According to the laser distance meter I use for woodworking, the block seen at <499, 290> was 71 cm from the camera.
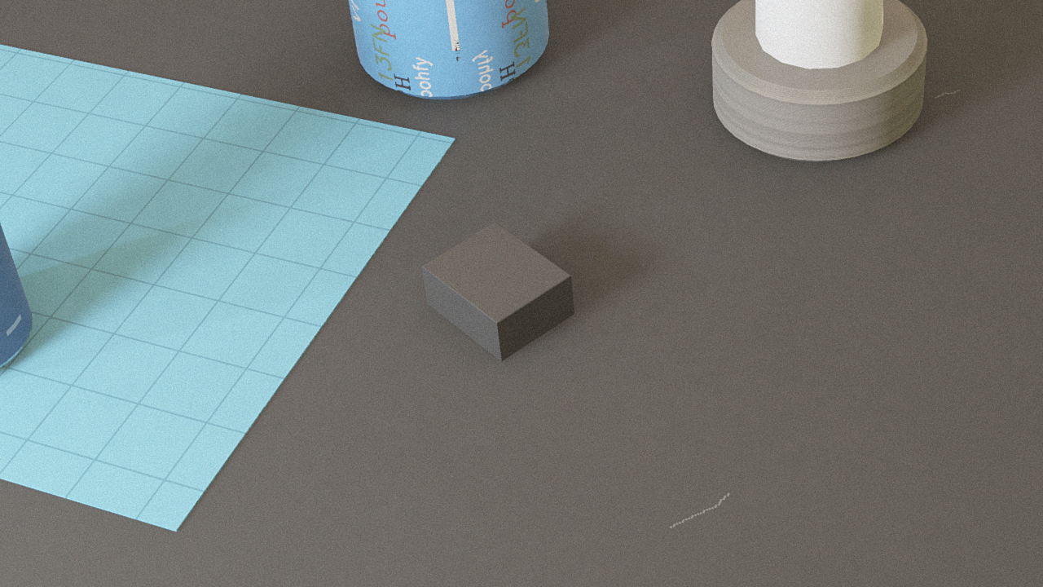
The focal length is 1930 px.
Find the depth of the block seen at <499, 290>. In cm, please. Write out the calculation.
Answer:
Distance ≈ 71.0 cm (your figure)
There's nothing to calculate: the depth is 71.0 cm.
